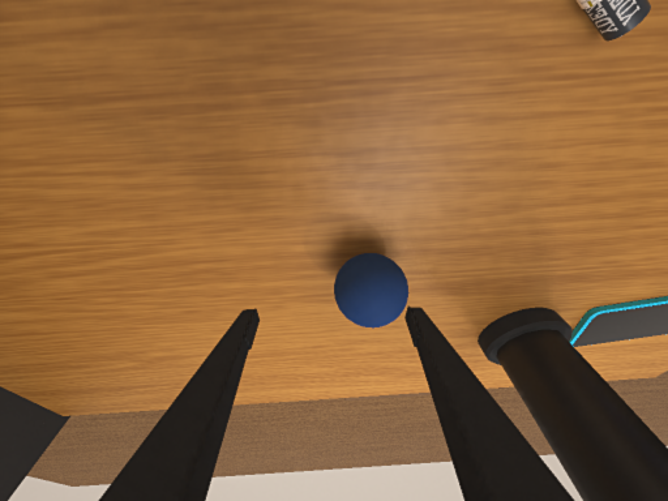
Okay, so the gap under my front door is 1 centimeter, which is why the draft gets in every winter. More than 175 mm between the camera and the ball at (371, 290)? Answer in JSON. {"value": false}
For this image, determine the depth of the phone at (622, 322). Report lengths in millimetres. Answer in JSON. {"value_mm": 257}
